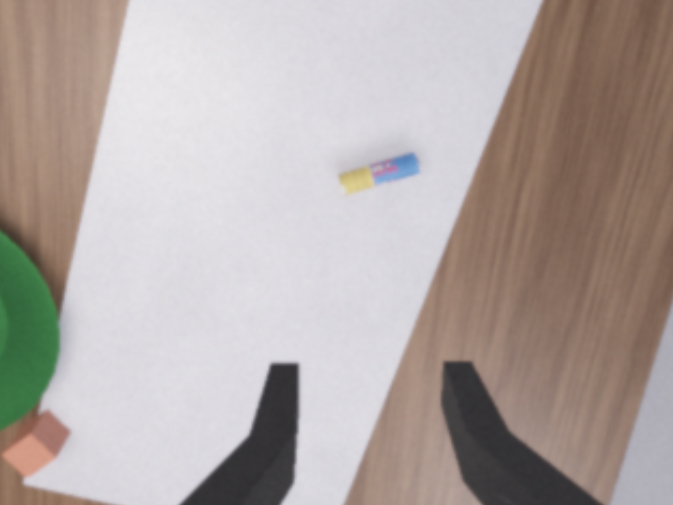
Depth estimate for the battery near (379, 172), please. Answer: It's roughly 414 millimetres from the lens.
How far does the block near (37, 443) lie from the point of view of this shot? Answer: The depth is 446 millimetres.
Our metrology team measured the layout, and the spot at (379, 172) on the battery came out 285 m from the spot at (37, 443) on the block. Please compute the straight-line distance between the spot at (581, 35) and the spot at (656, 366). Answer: It's about 1212 millimetres.
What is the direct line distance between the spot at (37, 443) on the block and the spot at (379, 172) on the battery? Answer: 285 m can't be right. It looks like about 285 millimetres.
